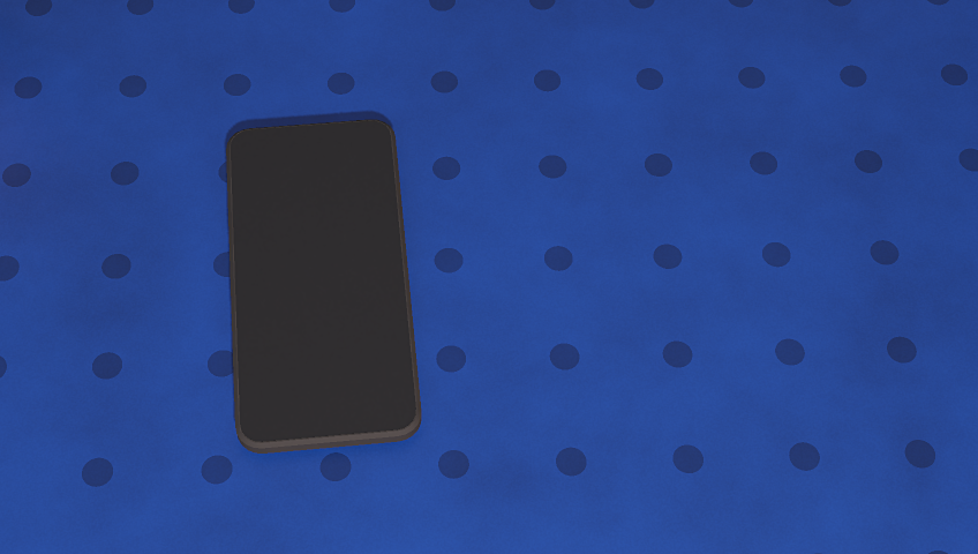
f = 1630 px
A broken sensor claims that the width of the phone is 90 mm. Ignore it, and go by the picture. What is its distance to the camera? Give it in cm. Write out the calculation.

Real size ≈ 7.0 cm
Edge pixels: (231, 293), (408, 278)
Size in the image = sqrt((408 - 231)^2 + (293 - 278)^2) = 178 px
Distance from the camera = focal length * real size / size in the image = 1630 * 7.0 / 178 = 64.1 cm
